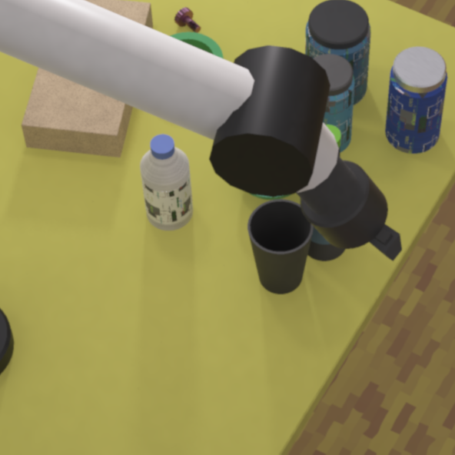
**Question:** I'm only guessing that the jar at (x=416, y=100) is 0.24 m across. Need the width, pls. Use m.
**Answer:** I'd estimate 0.07 m.

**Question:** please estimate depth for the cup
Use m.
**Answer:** Its depth is about 1.9 m.

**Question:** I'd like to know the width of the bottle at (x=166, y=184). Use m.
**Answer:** Looks like 0.06 m.

